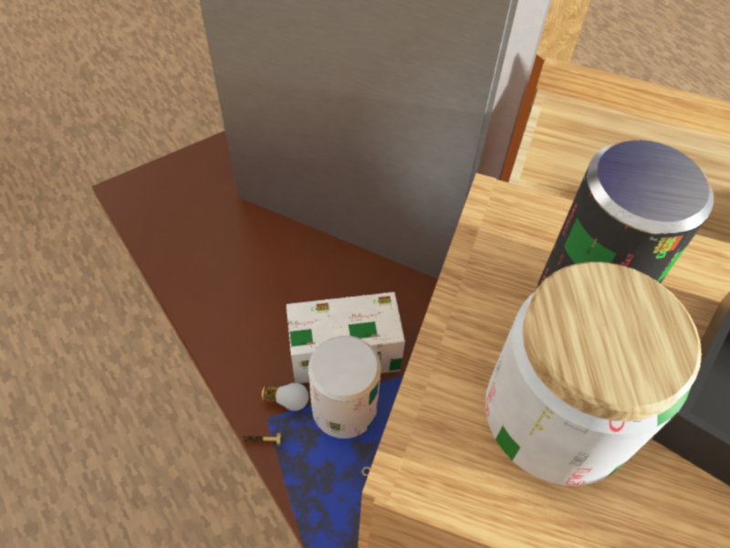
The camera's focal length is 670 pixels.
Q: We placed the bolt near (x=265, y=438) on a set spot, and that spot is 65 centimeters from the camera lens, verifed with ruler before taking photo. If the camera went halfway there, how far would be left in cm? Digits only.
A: 32.5
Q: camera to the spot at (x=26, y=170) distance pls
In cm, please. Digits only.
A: 193.8
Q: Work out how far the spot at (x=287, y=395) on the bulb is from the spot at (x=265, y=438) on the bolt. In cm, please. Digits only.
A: 4.6
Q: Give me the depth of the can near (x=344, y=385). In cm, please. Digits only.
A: 58.8
